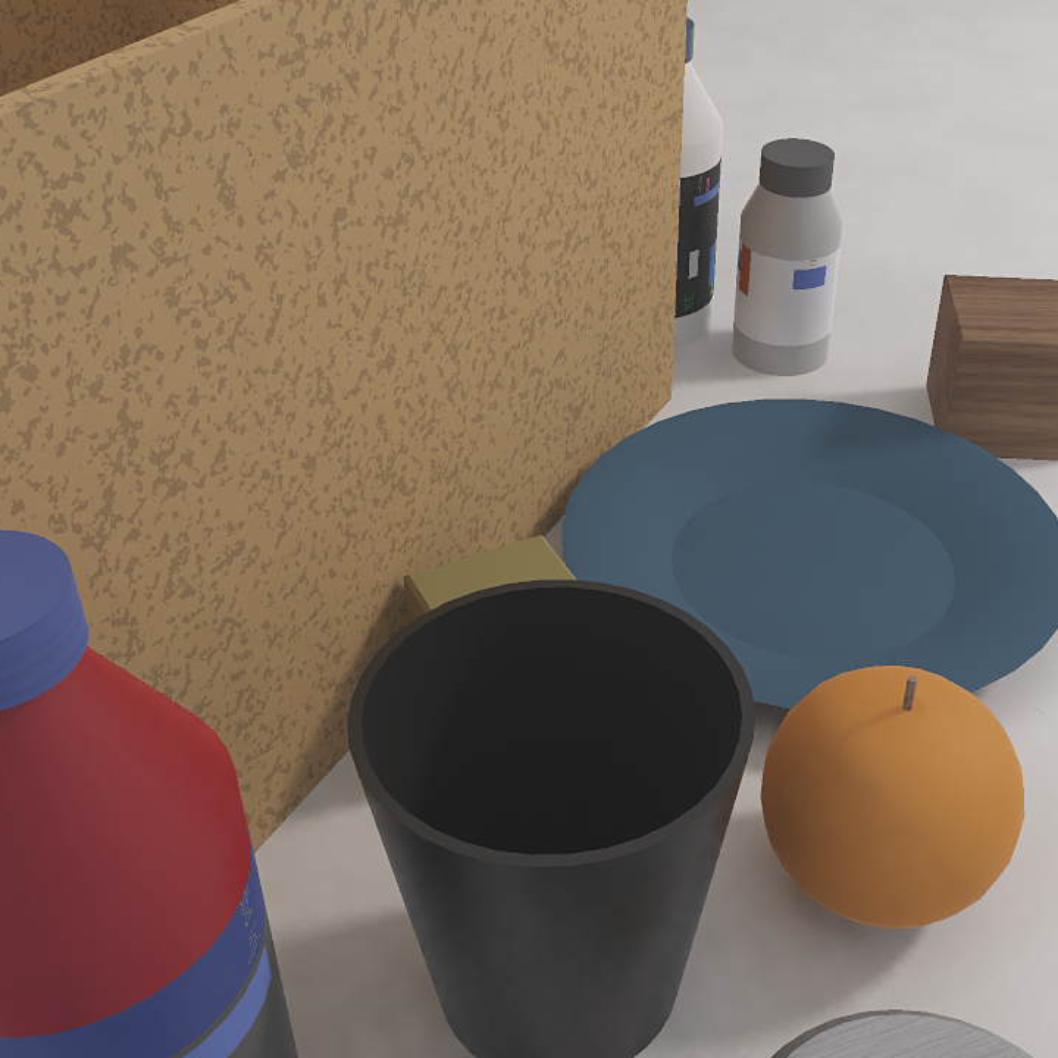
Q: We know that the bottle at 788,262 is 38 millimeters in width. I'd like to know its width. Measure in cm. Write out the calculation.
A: Actual size = 3.8 cm (your figure)
There's nothing to calculate: the width is 3.8 cm.
